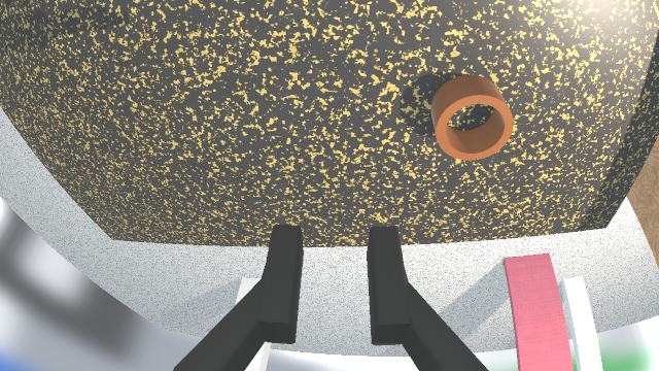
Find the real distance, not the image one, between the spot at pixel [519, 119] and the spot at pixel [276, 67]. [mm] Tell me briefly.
~333 mm
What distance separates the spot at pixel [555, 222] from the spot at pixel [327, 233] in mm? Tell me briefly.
Just about 469 mm.
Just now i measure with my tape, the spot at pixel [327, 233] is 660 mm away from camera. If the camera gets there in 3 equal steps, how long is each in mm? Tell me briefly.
Going by the figure you gave, it's 220 mm.
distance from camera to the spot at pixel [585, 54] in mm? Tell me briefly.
Depth: 303 mm.
